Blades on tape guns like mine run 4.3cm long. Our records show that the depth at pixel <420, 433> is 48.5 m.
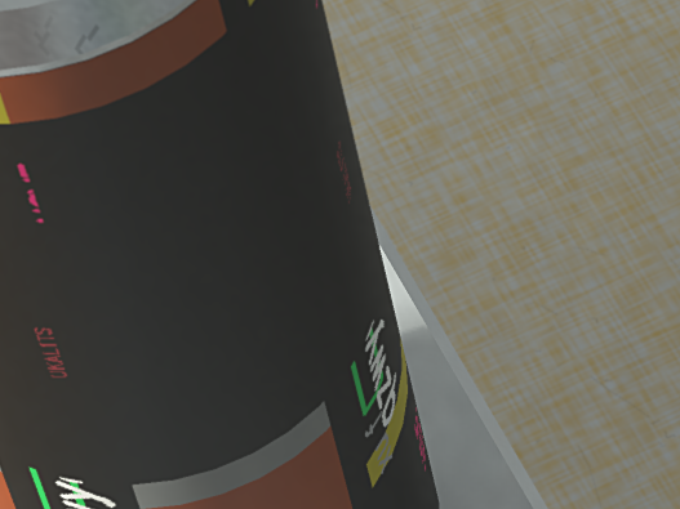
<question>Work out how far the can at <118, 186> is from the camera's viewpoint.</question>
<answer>40.4cm</answer>
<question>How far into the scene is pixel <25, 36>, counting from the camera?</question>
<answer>38.8cm</answer>
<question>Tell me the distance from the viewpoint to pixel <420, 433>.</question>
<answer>About 48.5cm, going by the photo. Is 48.5 m a typo?</answer>
